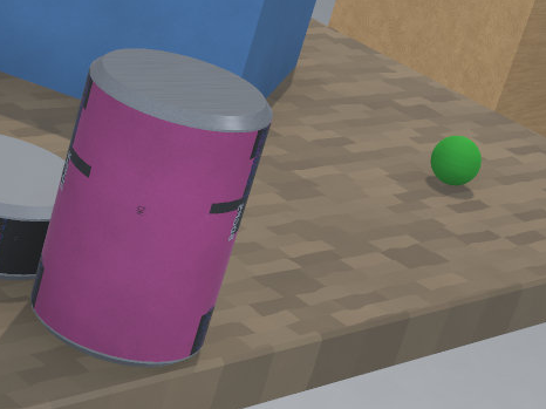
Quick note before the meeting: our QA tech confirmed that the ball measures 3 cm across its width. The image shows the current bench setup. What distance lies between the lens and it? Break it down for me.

Real size ≈ 3.0 cm, as given
Edge pixels: (431, 160), (480, 160)
Apparent size = 480 - 431 = 49 px
Focal length ≈ 1720 px
Distance from the camera = focal length * real size / apparent size = 1720 * 3.0 / 49 = 105.3 cm
